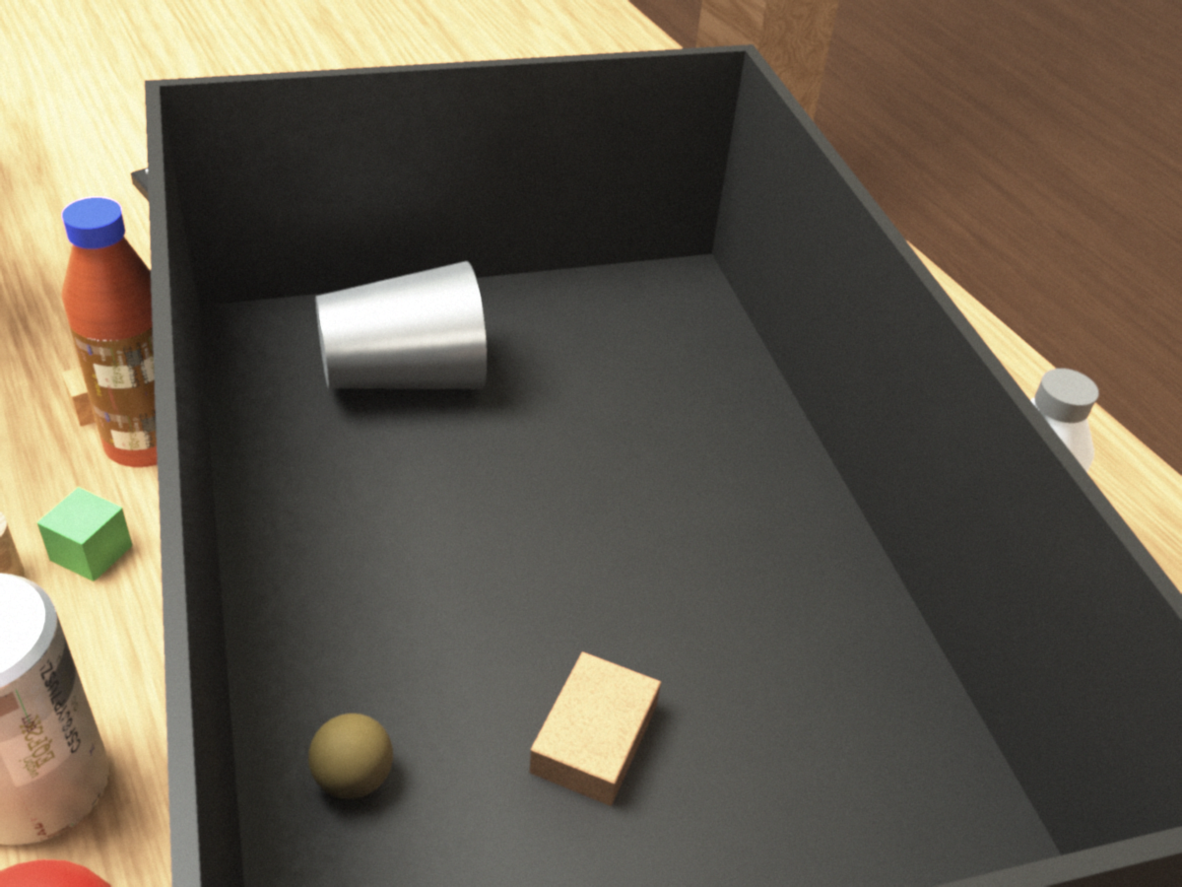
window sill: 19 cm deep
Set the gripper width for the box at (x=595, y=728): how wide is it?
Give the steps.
Depth ≈ 61.3 cm
Endpoints: (553, 708), (637, 746)
Apparent span = √((637 − 553)² + (746 − 708)²) = 92 px
Focal length ≈ 1240 px
Physical span = depth × apparent span ÷ focal length = 61.3 × 92 ÷ 1240 = 4.5 cm
